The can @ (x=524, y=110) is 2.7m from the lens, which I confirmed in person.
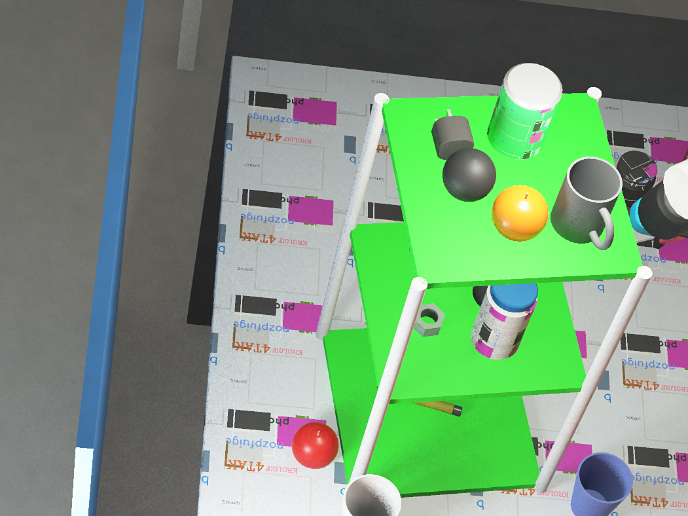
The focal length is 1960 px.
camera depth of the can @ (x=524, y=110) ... 2.7m
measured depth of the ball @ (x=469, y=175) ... 2.7m
